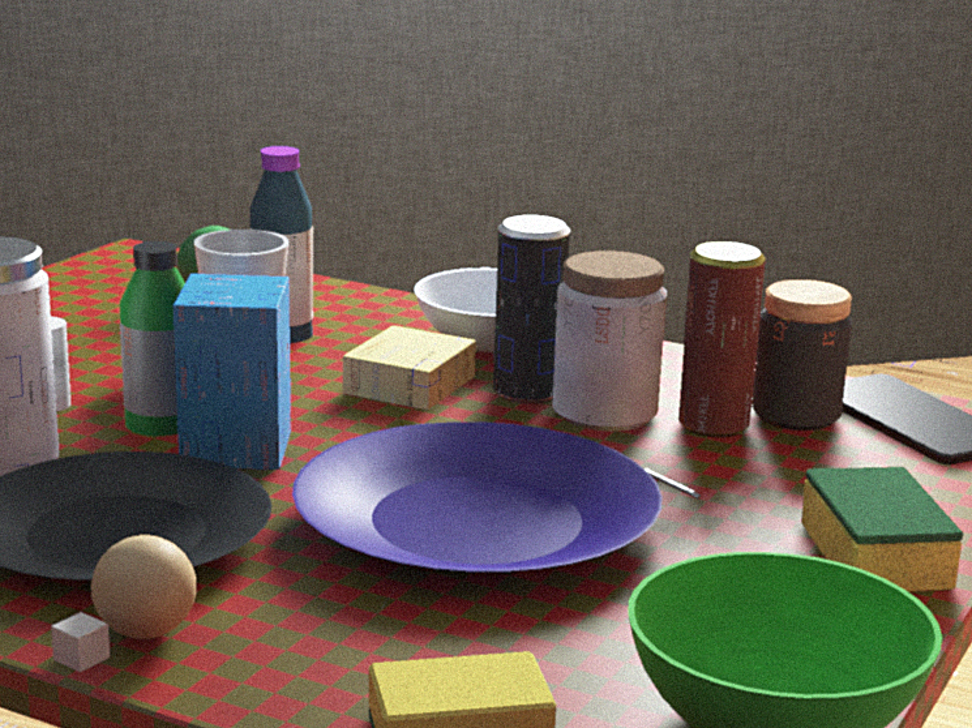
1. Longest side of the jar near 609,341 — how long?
About 130 mm.
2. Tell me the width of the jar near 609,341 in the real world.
About 77 mm.
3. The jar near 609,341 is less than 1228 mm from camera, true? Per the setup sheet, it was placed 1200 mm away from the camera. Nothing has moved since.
Yes.
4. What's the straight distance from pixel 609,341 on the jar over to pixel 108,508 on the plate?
About 350 mm.
